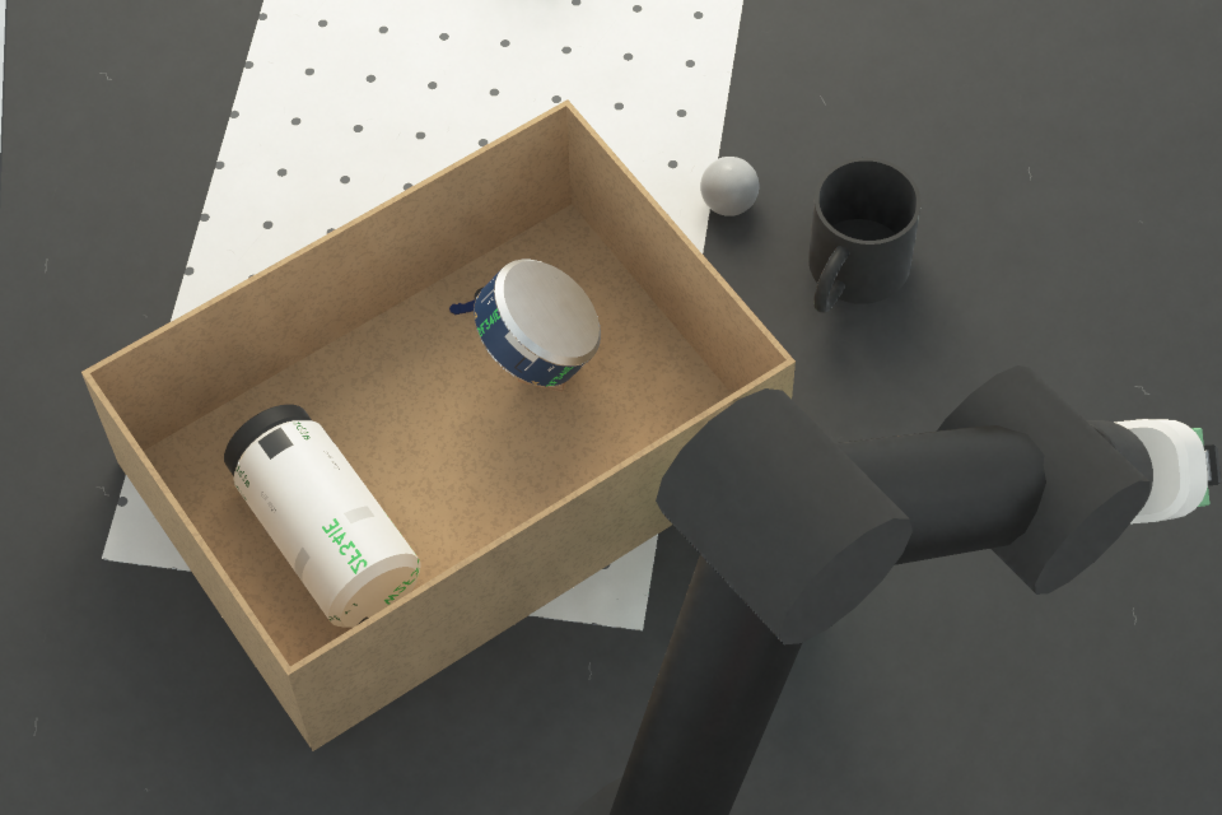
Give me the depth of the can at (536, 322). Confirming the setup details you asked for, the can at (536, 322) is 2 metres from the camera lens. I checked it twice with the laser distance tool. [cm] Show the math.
Distance = 200.0 cm, as given
There's nothing to calculate: the depth is 200.0 cm.
